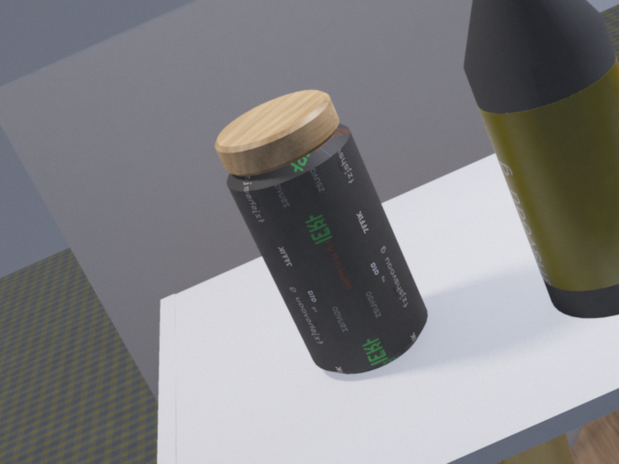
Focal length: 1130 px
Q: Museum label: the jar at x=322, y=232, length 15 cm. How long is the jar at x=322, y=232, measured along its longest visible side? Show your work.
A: Physical size ~ 15.0 cm (your figure)
There's nothing to calculate: the length is 15.0 cm.
